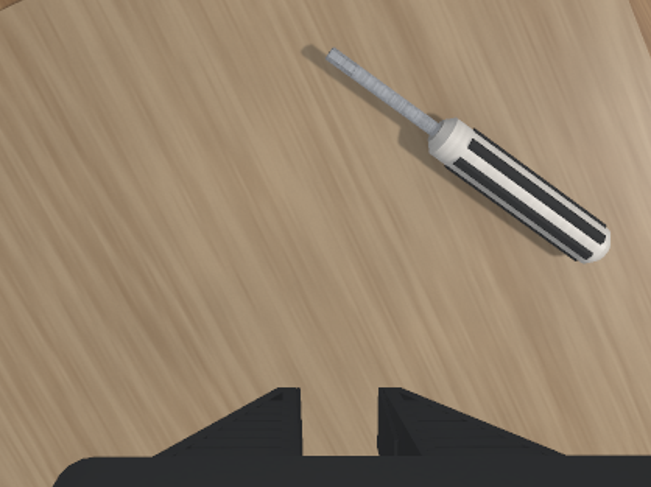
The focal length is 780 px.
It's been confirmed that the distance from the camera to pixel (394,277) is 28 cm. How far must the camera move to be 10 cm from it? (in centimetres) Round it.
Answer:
18 cm
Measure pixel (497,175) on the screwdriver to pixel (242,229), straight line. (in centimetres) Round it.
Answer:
around 9 cm
